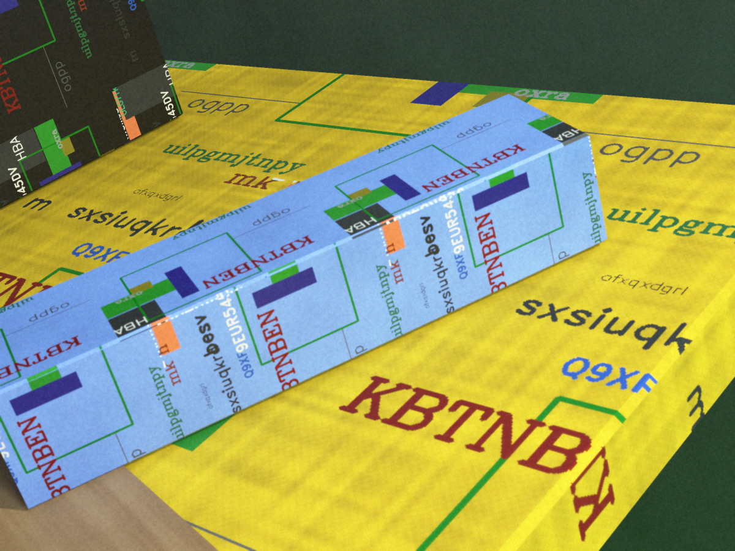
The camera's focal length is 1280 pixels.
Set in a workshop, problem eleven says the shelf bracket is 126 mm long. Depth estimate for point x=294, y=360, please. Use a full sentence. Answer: Along the camera's viewing axis, point x=294, y=360 is 342 mm out.
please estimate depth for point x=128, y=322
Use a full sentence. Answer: The camera sees point x=128, y=322 at a depth of 325 mm.
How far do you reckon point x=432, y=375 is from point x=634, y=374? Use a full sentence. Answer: The direct distance between point x=432, y=375 and point x=634, y=374 works out to 53 mm.
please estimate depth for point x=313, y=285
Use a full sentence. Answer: In camera coordinates, point x=313, y=285 has a depth of 336 mm.
